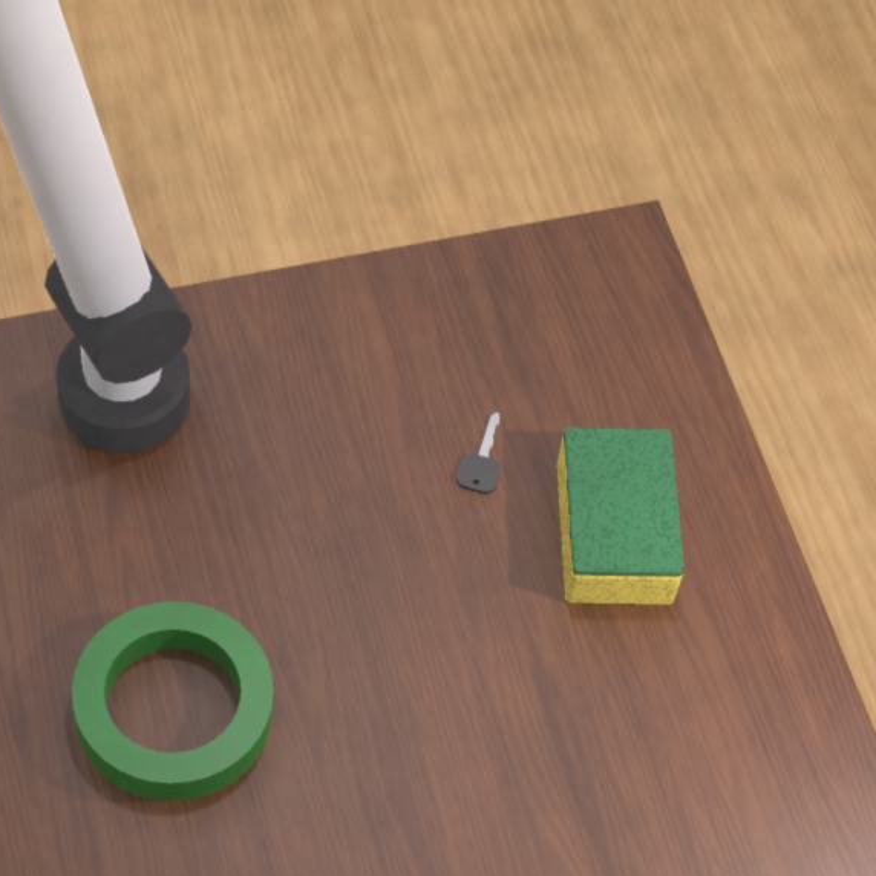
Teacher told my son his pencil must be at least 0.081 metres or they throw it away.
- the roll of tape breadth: 0.11 metres
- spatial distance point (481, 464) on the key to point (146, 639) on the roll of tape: 0.23 metres
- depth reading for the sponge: 1.32 metres
